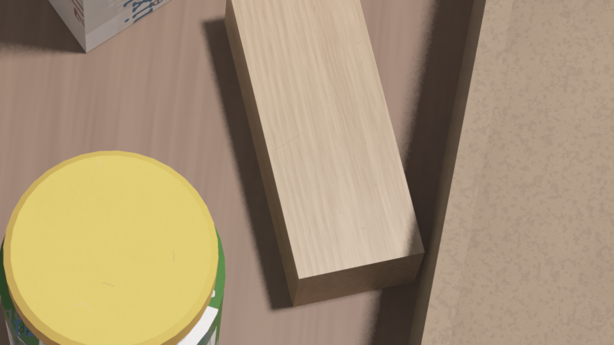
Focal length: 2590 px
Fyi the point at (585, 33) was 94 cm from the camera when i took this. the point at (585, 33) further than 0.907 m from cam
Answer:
yep
